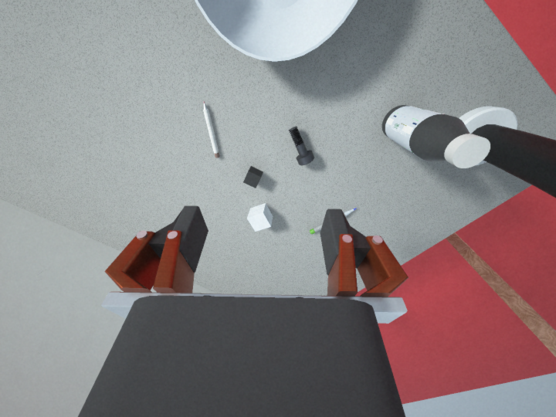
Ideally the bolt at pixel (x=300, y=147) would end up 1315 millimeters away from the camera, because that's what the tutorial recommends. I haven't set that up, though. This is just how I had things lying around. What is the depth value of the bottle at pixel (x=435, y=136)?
211 millimeters.
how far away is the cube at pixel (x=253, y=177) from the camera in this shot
367 millimeters.
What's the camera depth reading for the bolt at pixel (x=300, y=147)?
333 millimeters.
